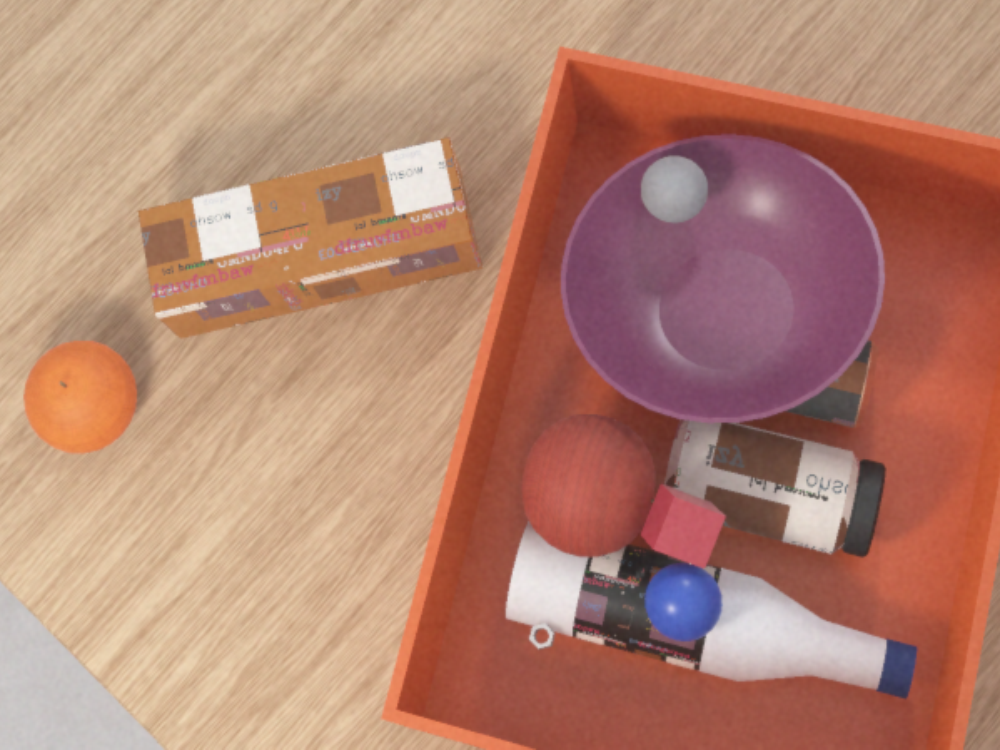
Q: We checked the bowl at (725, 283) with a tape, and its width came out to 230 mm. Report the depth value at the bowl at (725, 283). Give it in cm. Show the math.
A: Physical span = 23.0 cm (your figure)
Edges: (561, 278), (883, 278)
Span in the image = 883 − 561 = 322 px
Focal length ≈ 2010 px
Distance from the camera = focal length × physical span / span in the image = 2010 × 23.0 / 322 = 143.6 cm
